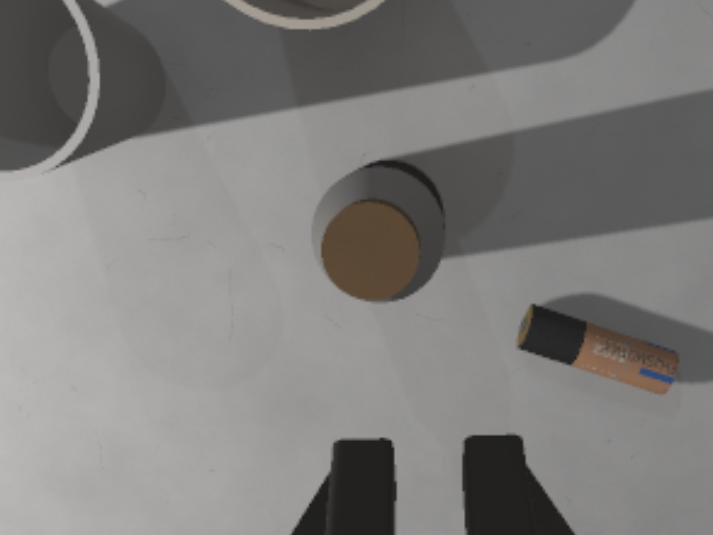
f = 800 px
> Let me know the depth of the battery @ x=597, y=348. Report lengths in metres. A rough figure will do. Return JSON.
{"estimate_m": 0.34}
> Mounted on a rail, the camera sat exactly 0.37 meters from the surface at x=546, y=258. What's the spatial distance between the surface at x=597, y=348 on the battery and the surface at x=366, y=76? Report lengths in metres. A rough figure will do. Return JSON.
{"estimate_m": 0.16}
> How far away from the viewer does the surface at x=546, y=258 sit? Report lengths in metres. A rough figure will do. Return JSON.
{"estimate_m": 0.37}
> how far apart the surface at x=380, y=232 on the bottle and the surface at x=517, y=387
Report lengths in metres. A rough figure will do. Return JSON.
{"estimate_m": 0.16}
